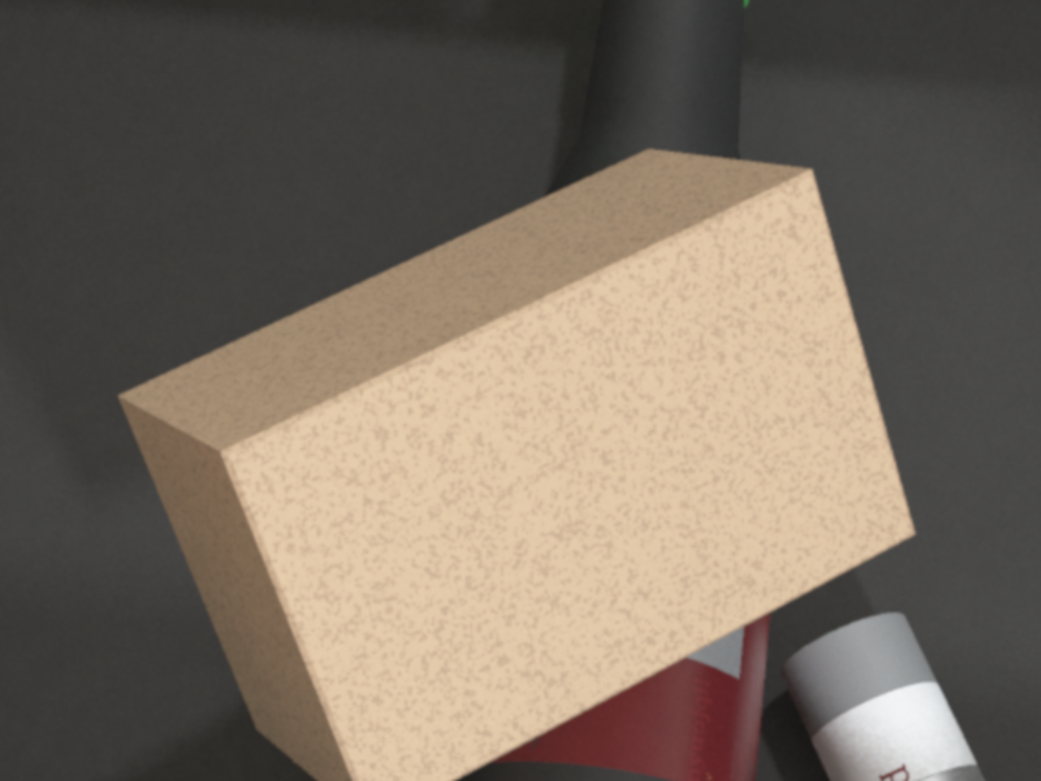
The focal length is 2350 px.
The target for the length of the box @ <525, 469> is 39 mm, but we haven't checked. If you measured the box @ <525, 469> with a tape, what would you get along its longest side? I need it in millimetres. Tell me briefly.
Maybe 112 mm.
